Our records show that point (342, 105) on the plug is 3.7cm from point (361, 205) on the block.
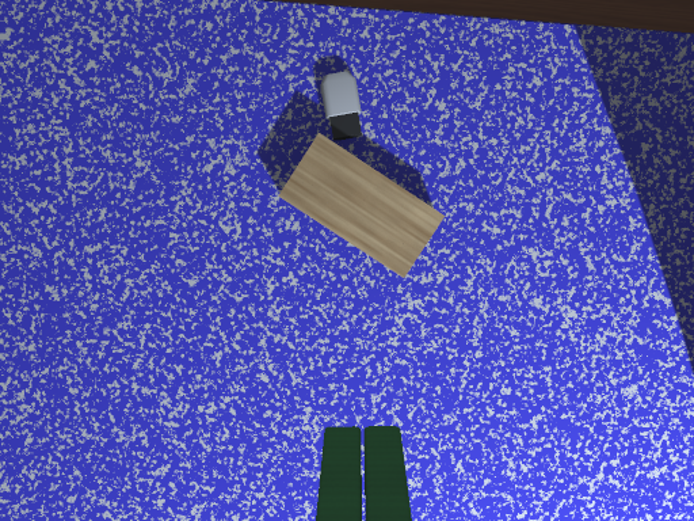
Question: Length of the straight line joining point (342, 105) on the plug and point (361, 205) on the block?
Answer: 3.7cm.

